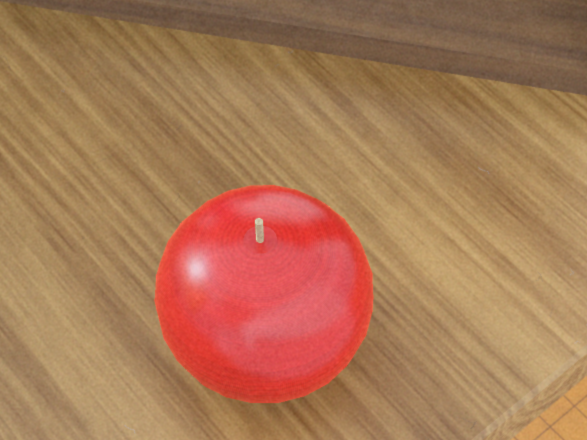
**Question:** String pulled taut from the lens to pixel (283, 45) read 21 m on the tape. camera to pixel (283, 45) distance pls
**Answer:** I think there's been a mix-up: it looks like 20.8 inches, not 21 m.

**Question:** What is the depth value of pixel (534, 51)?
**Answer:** Roughly 20 inches.

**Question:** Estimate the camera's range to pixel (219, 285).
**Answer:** I'd estimate 15.5 inches.

